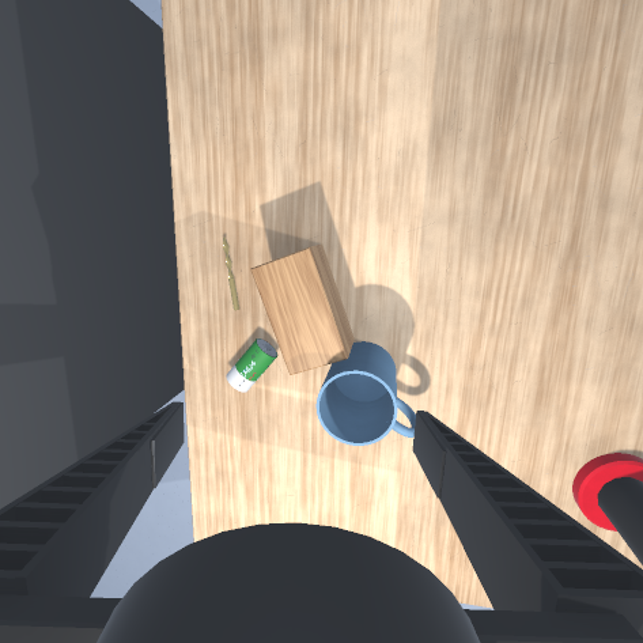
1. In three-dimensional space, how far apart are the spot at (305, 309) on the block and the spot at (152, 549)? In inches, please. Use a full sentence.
The distance from the spot at (305, 309) on the block to the spot at (152, 549) is 64.3 inches.
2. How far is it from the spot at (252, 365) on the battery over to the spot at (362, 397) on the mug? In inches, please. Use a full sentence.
Going straight from the spot at (252, 365) on the battery to the spot at (362, 397) on the mug covers 5.4 inches.
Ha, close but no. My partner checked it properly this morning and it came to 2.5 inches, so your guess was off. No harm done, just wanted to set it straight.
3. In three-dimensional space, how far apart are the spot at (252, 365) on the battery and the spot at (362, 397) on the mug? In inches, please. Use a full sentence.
In the real scene, the spot at (252, 365) on the battery and the spot at (362, 397) on the mug are separated by 2.5 inches, point to point.
